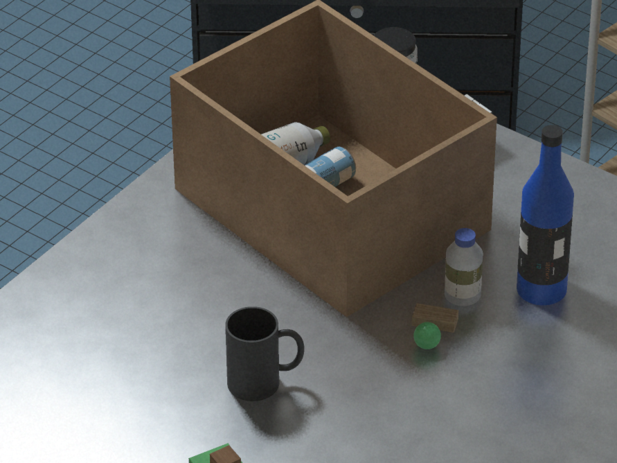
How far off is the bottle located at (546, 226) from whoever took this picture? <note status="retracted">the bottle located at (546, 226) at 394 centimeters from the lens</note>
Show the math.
Actual size ~ 7.6 cm
Opposite edges: (520, 213), (572, 217)
Size in the image = sqrt((572 - 520)**2 + (217 - 213)**2) = 52 px
Focal length ~ 2770 px
Distance = focal length * actual size / size in the image = 2770 * 7.6 / 52 = 404.8 cm
